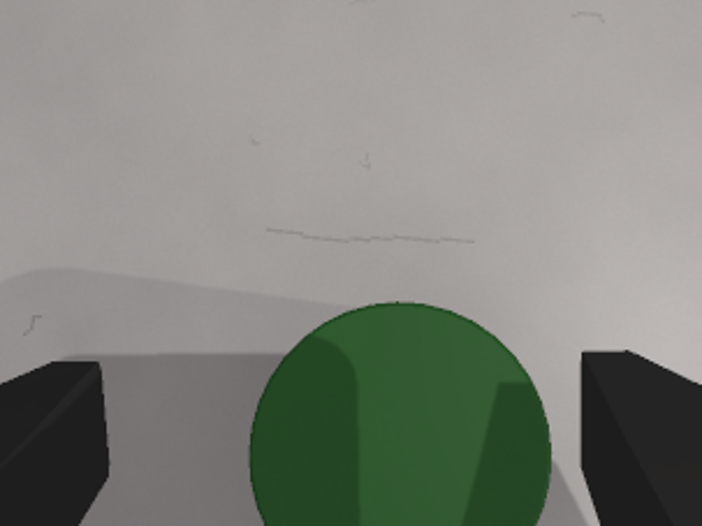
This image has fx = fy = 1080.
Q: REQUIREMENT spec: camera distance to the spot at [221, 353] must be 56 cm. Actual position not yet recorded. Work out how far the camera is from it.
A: 25.1 cm.
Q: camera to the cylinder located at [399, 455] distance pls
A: 20 cm.
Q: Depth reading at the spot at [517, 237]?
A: 24.4 cm.
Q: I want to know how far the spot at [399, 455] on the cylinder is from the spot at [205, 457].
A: 6.5 cm.
